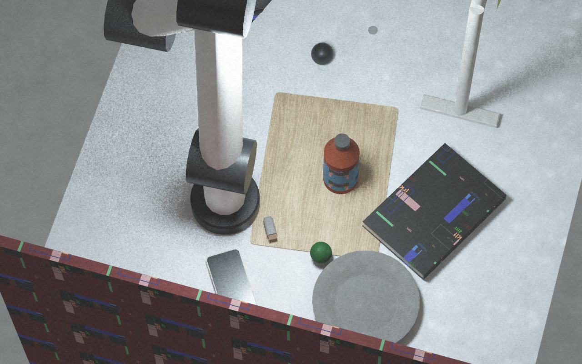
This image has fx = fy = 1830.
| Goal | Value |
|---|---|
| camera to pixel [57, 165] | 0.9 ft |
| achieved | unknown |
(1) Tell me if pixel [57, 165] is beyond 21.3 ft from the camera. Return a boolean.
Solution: False
